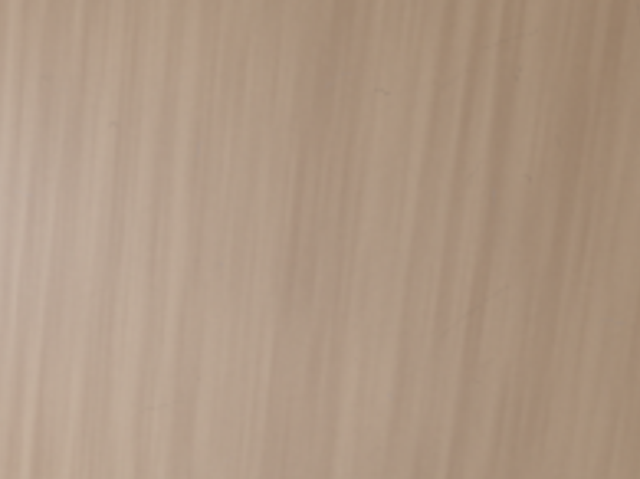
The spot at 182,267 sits 31 cm from the camera.
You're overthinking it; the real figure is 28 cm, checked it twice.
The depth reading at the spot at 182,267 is 28 cm.
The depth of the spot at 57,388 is 30 cm.
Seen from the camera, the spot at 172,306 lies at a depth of 28 cm.
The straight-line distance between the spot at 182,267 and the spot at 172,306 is 1 cm.
